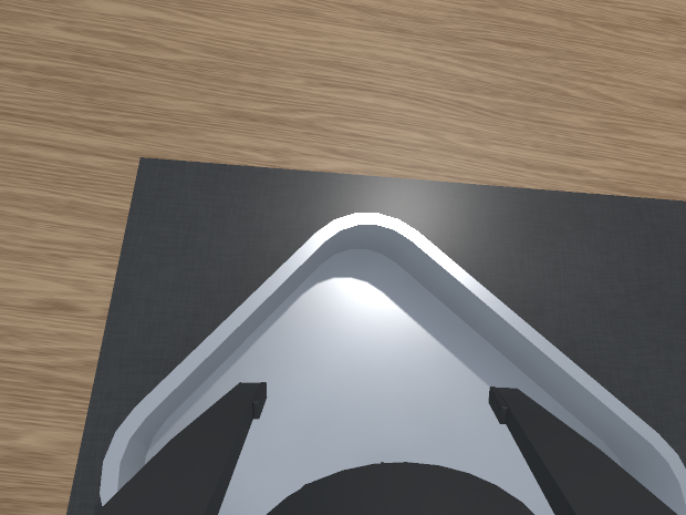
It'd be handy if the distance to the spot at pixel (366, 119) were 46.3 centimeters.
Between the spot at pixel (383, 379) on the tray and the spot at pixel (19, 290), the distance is 20.2 centimeters.
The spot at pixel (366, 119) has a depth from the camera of 31.1 centimeters.
